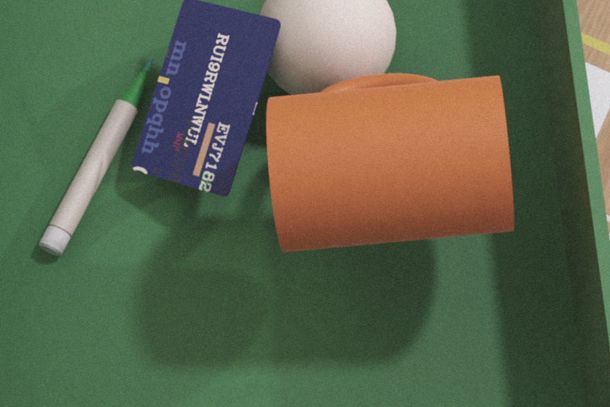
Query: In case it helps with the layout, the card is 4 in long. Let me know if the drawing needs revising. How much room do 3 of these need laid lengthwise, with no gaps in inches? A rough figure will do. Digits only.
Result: 12
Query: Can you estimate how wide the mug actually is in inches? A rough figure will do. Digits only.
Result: 5
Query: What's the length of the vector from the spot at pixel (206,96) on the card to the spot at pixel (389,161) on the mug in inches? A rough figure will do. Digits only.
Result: 6
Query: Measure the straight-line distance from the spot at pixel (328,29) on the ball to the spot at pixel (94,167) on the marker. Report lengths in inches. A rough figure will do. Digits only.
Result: 6
